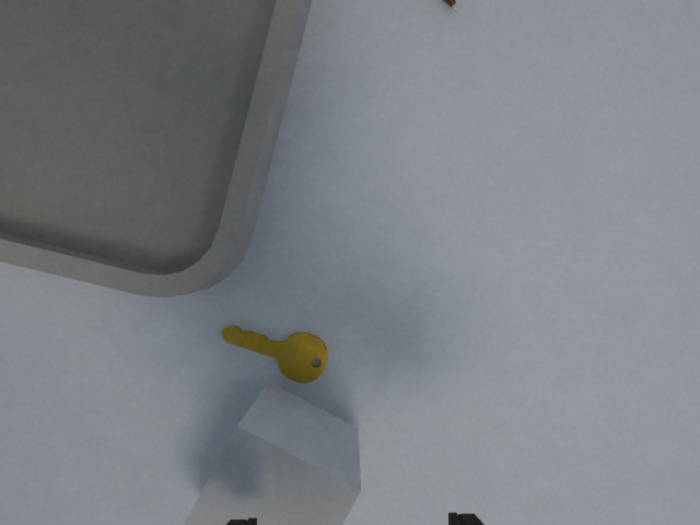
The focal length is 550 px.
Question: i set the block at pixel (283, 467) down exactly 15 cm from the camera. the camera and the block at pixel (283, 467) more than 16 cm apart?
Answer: no

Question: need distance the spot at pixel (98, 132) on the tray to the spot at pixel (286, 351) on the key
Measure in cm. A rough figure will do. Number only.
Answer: 11

